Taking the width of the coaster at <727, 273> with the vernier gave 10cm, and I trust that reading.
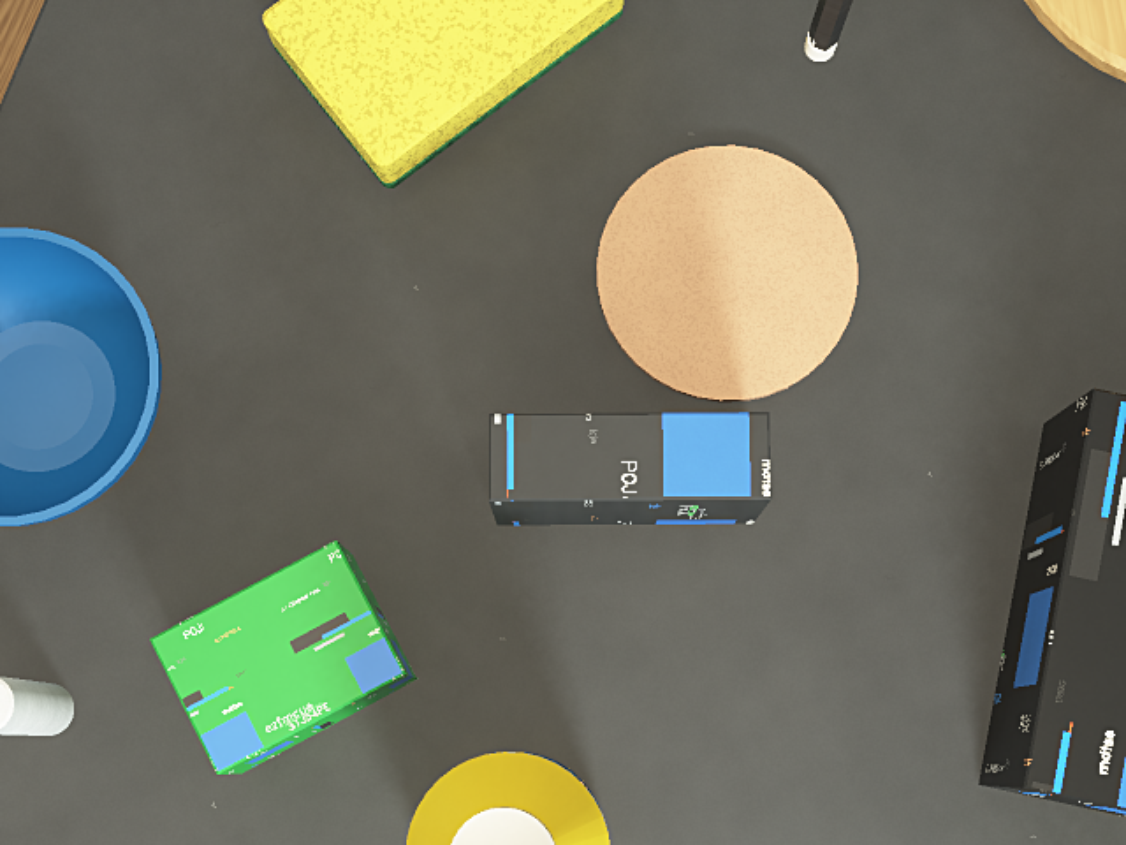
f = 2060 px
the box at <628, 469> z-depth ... 71cm
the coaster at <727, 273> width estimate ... 10cm
